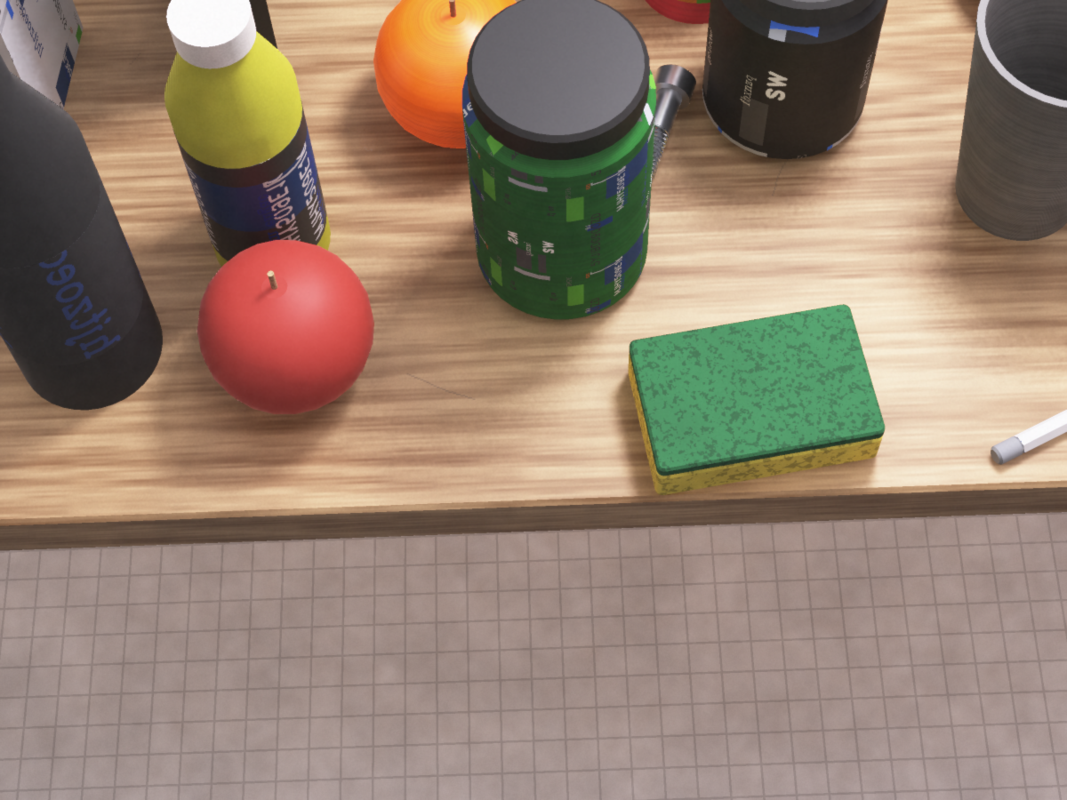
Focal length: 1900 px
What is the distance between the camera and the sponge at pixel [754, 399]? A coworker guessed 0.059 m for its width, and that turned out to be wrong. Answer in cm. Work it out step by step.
True span ≈ 6.3 cm
Edge pixels: (742, 321), (770, 475)
Span in pixels = √((770 - 742)² + (475 - 321)²) = 157 px
Distance from the camera = focal length × true span / span in pixels = 1900 × 6.3 / 157 = 76.2 cm
